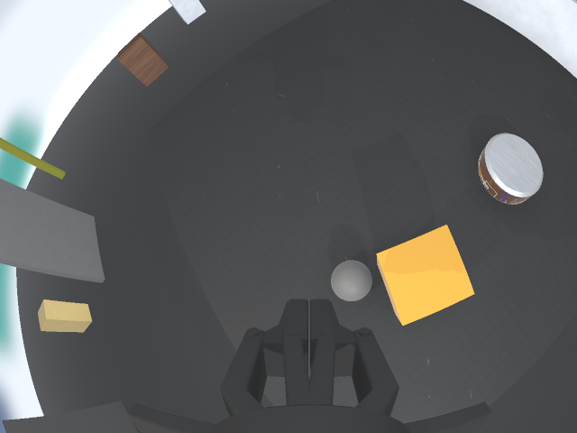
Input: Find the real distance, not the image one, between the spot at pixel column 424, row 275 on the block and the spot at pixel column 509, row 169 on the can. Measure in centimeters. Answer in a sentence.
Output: I get 17.9 centimeters.
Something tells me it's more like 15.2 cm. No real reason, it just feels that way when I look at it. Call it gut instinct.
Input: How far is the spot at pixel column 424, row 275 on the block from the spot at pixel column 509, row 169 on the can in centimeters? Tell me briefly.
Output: About 17.9 centimeters apart.
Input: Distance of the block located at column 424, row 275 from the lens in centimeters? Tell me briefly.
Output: About 16.7 centimeters from the camera.
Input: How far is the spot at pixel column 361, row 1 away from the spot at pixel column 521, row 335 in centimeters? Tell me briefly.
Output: Straight line: 66.7 centimeters.
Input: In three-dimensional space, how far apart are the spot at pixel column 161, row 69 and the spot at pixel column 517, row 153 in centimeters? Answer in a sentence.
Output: The distance is about 248.9 centimeters.
